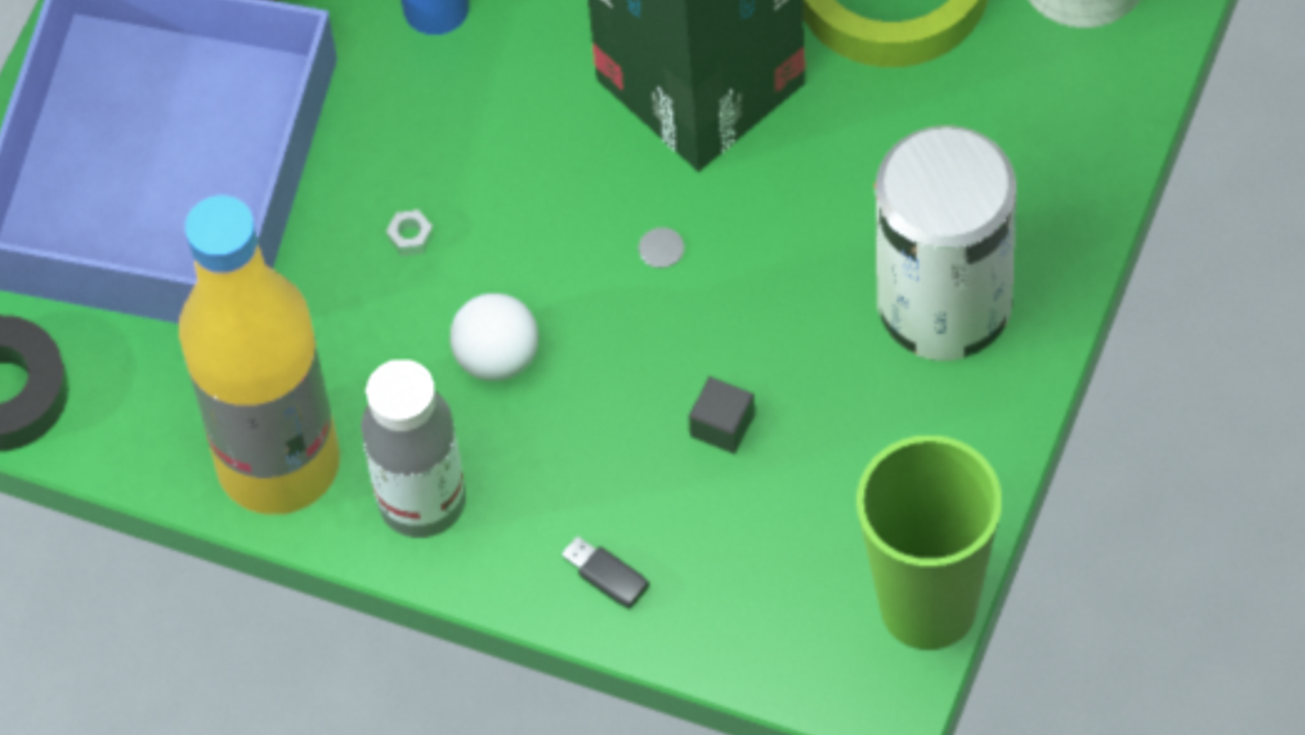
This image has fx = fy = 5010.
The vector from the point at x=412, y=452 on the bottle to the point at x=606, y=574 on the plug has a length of 0.4 ft.
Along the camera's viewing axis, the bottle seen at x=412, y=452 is 7.6 ft out.
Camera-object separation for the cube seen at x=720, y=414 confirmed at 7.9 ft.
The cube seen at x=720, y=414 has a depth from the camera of 7.9 ft.
